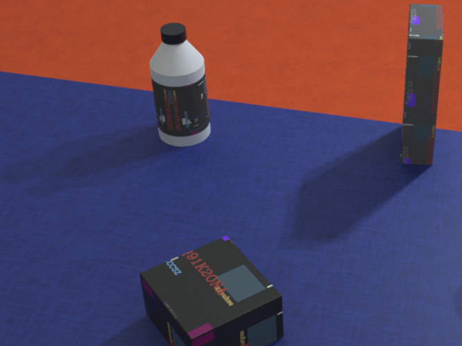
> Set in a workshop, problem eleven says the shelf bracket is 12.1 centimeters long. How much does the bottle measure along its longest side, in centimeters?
15.5 cm.
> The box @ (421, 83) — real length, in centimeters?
19.3 cm.
